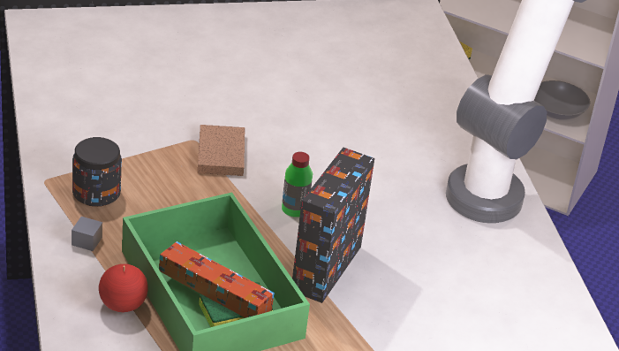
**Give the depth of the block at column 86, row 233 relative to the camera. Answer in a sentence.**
I'd estimate 2.57 m.

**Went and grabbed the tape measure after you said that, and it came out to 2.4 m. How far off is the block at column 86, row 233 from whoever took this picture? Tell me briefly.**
2.4 m.

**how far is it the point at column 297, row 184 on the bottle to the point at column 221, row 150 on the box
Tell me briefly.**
0.19 m

